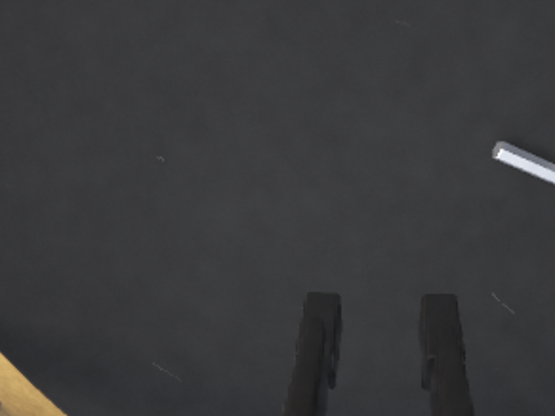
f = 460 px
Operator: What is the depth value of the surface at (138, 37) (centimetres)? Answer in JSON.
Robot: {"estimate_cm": 16.3}
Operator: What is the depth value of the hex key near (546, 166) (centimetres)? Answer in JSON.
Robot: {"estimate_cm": 15.9}
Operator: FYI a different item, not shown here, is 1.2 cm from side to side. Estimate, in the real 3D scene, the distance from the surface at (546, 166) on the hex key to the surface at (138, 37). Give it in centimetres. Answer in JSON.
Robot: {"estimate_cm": 16.8}
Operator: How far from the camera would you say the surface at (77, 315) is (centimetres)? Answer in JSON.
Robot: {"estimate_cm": 26.6}
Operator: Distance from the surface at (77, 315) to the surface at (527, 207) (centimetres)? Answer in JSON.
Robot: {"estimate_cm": 25.9}
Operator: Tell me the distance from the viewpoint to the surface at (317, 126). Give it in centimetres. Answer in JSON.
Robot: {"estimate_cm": 17.3}
